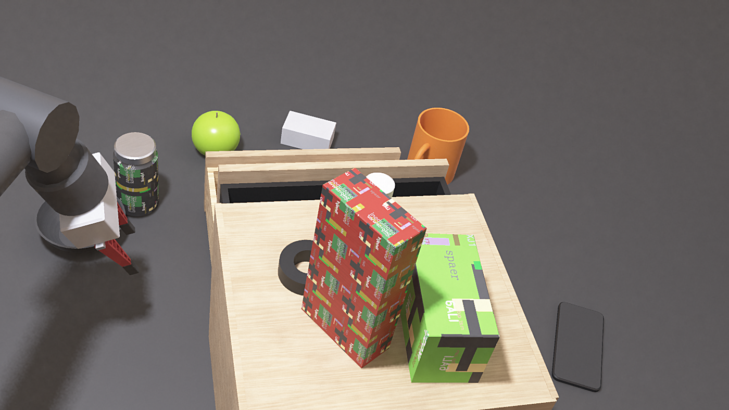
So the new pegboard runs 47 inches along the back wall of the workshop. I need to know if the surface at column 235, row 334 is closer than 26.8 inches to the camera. no
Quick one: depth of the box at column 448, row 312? 30.2 inches
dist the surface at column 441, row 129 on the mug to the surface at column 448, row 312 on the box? 26.6 inches
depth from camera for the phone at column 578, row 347 46.6 inches
